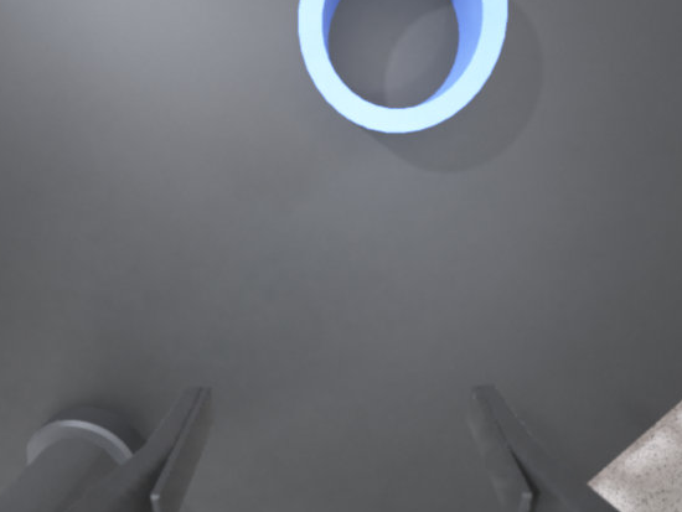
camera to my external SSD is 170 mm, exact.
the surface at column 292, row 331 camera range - 306 mm
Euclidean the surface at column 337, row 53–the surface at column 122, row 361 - 267 mm
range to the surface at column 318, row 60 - 210 mm
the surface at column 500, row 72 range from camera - 253 mm
